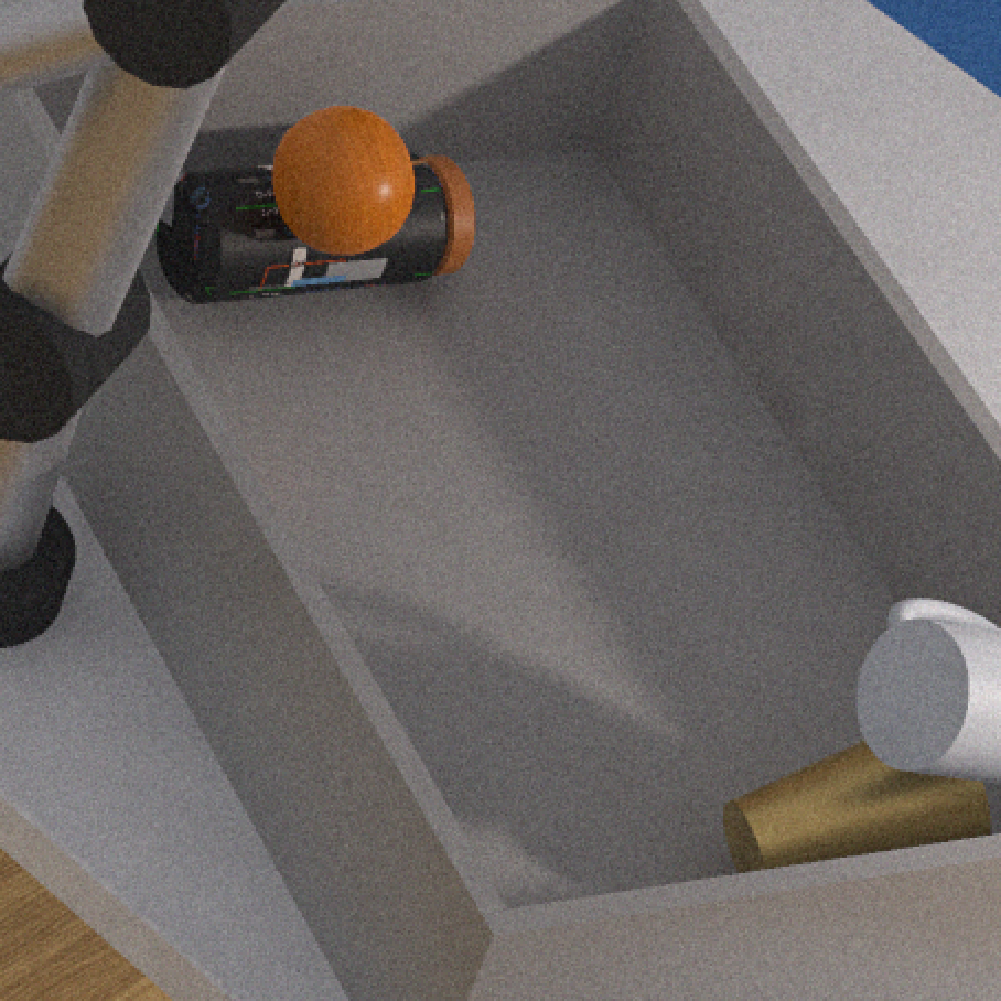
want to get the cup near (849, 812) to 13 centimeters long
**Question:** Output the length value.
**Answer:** 11 centimeters

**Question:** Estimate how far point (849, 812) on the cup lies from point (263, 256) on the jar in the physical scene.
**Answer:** 42 centimeters

